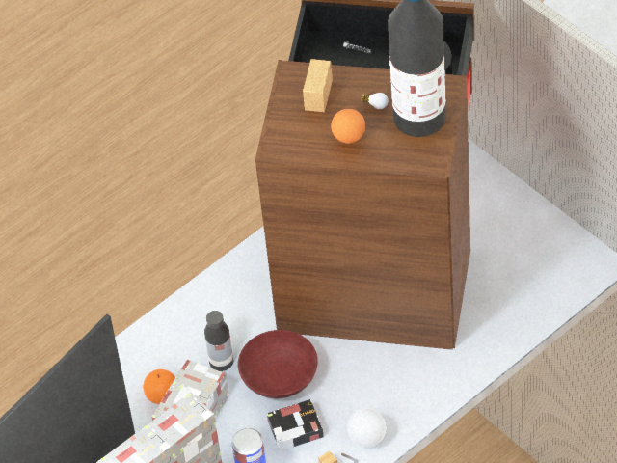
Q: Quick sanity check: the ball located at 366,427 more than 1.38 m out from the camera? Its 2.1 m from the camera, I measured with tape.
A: Yep
